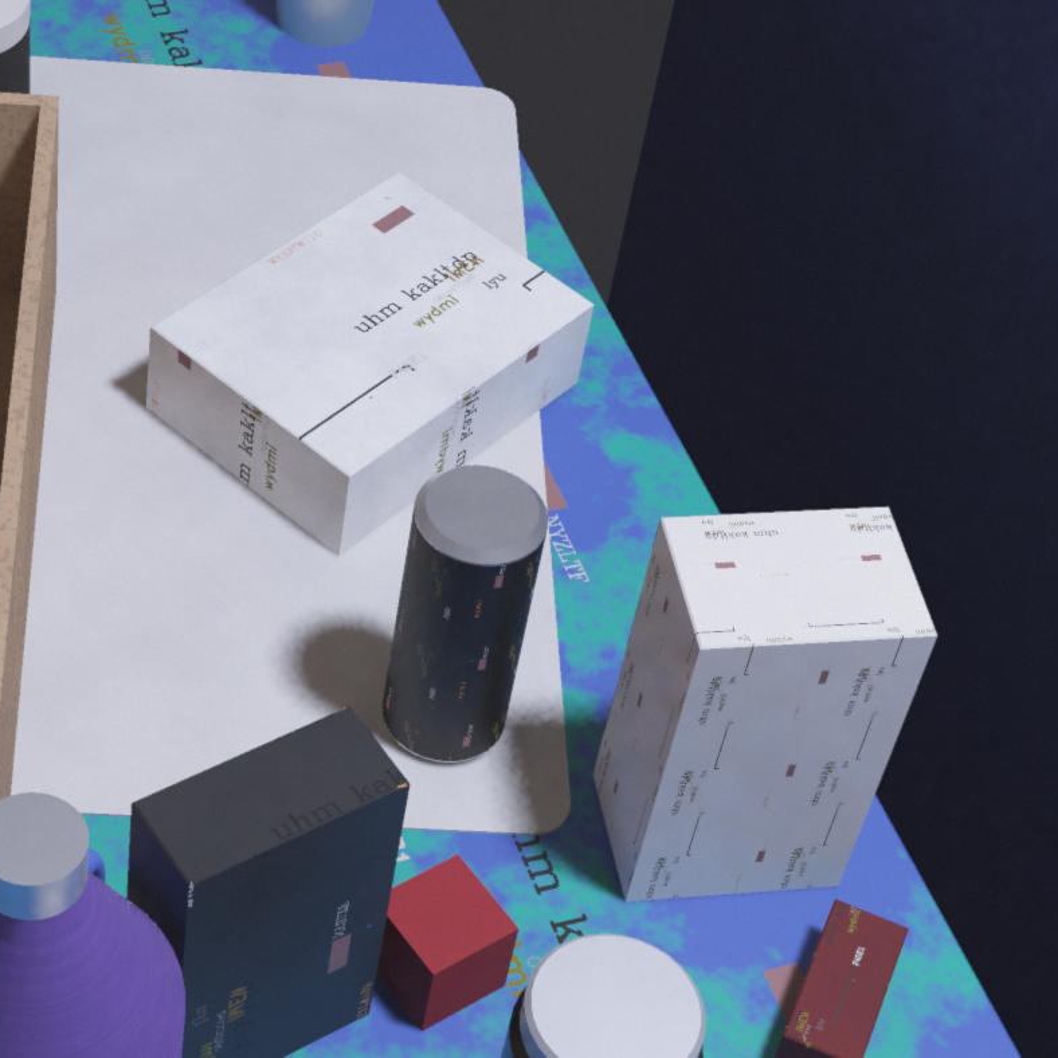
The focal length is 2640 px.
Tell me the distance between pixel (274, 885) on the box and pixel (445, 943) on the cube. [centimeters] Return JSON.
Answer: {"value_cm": 11.7}
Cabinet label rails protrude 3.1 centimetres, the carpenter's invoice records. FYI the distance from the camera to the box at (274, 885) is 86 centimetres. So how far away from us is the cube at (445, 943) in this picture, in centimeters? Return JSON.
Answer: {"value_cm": 94.7}
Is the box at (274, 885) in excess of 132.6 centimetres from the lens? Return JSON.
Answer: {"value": false}
